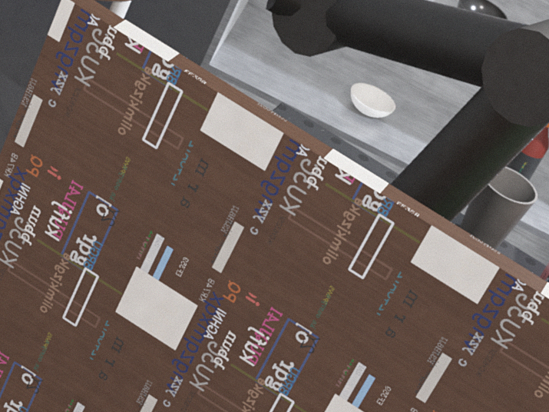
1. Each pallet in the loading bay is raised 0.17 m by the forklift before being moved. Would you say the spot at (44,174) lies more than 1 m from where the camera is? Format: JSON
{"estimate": true}
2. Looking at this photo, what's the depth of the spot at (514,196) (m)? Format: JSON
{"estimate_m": 2.29}
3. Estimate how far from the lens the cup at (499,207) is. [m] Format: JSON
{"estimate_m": 2.23}
